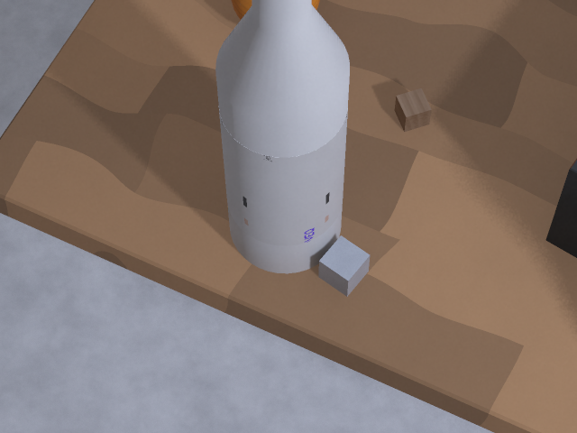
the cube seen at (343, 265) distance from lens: 36.3 in
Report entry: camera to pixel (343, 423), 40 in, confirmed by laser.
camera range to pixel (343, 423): 40 in
